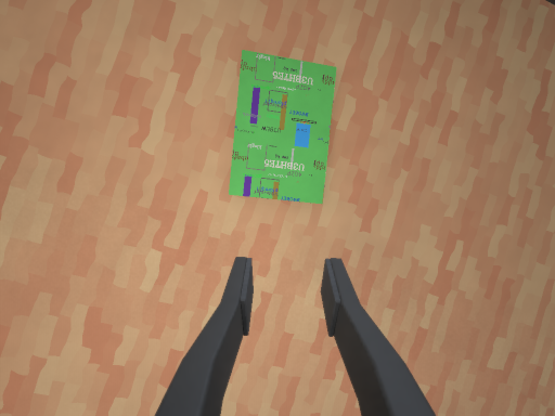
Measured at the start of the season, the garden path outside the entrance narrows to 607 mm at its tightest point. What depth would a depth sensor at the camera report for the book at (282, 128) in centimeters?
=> 34.9 cm.
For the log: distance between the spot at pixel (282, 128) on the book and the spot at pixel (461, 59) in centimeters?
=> 32.3 cm.
